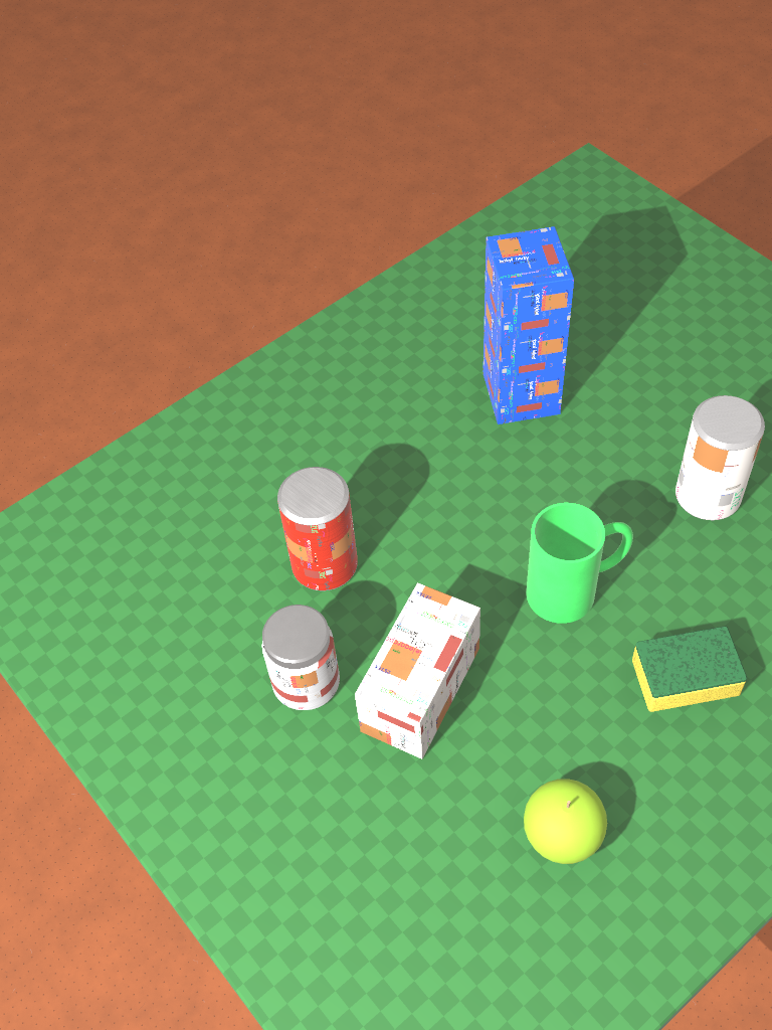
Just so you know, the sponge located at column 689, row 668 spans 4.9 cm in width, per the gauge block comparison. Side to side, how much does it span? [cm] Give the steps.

True size = 4.9 cm (from the question)
No estimate is needed, so the answer is 4.9 cm.
